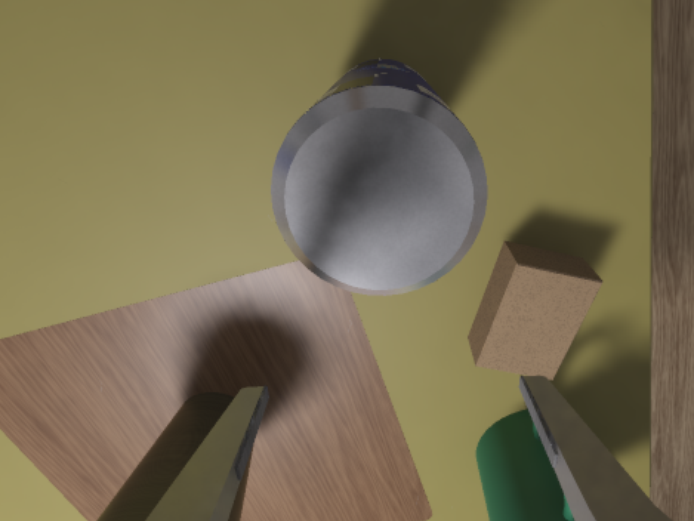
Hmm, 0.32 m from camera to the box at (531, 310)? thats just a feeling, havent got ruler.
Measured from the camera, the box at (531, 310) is 0.236 m away.
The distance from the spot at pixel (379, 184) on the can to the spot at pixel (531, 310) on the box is 0.164 m.
